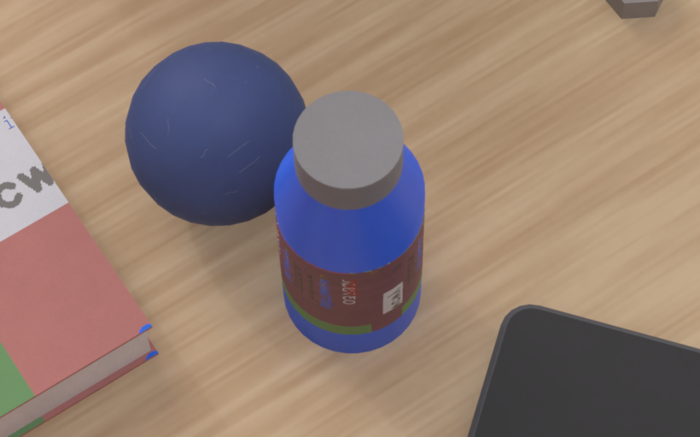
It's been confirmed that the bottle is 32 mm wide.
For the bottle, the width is 32 mm.
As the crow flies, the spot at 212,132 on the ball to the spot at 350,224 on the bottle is 50 mm.
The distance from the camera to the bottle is 464 mm.
